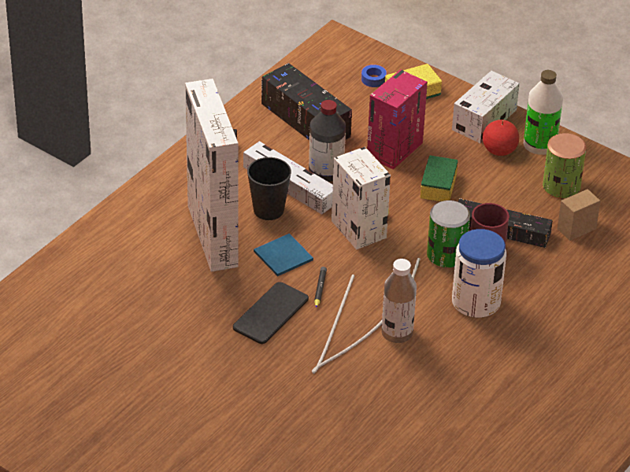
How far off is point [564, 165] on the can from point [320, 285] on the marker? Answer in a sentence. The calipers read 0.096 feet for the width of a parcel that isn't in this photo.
Measured point to point, point [320, 285] on the marker and point [564, 165] on the can are 1.8 feet apart.
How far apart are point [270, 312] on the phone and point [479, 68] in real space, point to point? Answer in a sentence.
Between point [270, 312] on the phone and point [479, 68], the distance is 7.4 feet.
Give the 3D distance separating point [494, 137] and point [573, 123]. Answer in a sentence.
The direct distance between point [494, 137] and point [573, 123] works out to 5.5 feet.
